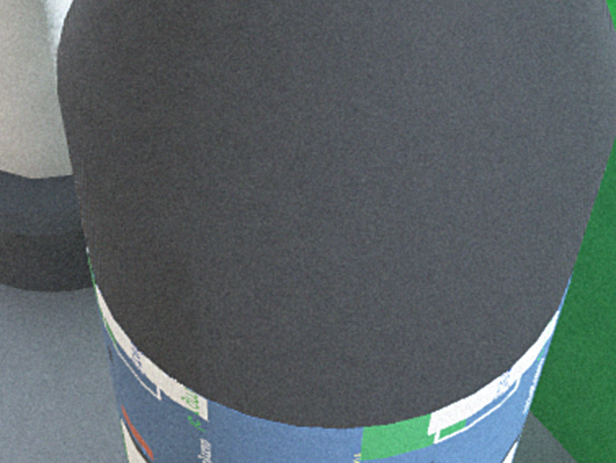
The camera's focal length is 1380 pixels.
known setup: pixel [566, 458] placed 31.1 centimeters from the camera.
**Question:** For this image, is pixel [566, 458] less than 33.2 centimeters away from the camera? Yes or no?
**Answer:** Yes.

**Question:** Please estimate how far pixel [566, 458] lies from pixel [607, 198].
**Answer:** Between pixel [566, 458] and pixel [607, 198], the distance is 8.4 centimeters.

